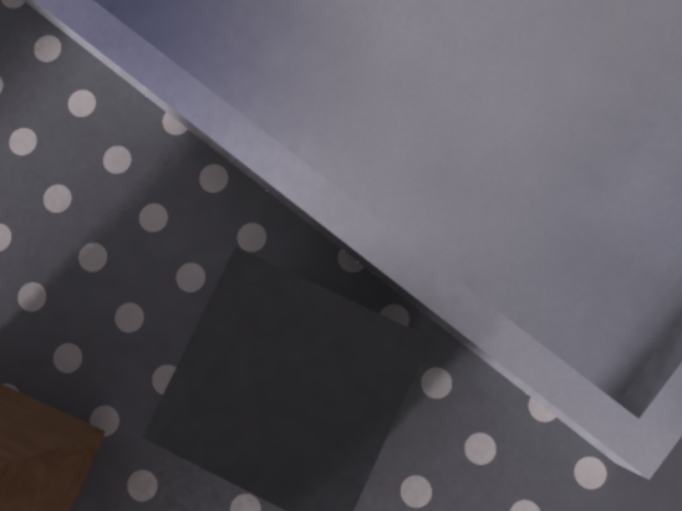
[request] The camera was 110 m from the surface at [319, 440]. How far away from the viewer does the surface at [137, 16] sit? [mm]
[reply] It's 165 mm away.
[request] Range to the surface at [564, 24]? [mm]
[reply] Estimated at 160 mm.
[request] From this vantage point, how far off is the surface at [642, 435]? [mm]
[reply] Its depth is about 134 mm.
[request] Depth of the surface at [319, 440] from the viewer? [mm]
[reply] That 110 m doesn't fit this picture. I'd estimate 108 mm.
